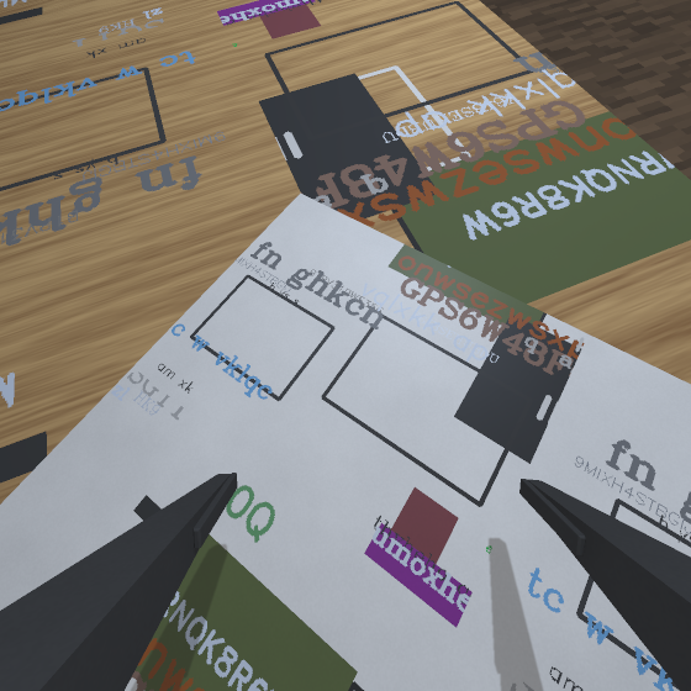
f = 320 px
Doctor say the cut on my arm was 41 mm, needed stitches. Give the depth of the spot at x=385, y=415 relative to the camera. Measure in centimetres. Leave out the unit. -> 12.1
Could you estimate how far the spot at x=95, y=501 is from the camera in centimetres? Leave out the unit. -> 11.4
